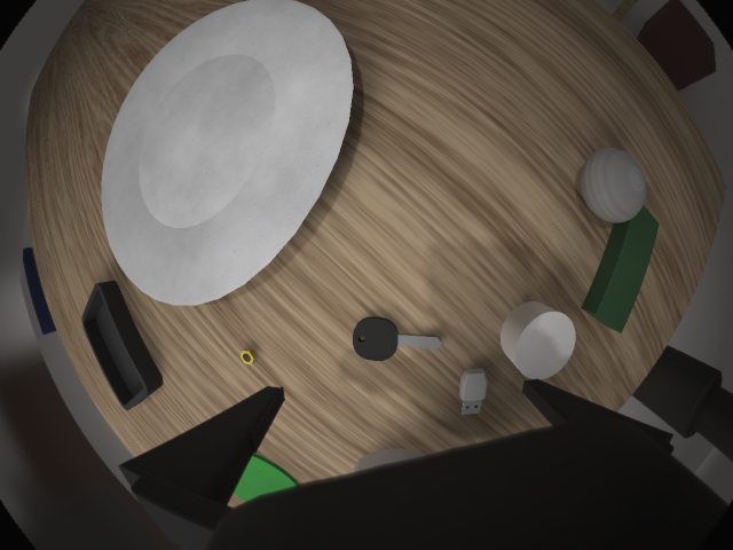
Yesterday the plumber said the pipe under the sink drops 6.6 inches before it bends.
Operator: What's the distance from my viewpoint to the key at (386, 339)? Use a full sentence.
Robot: The camera is separated from the key at (386, 339) by 5.7 inches.
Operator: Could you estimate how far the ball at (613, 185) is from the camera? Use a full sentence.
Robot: The range from the camera to the ball at (613, 185) is 3.4 inches.
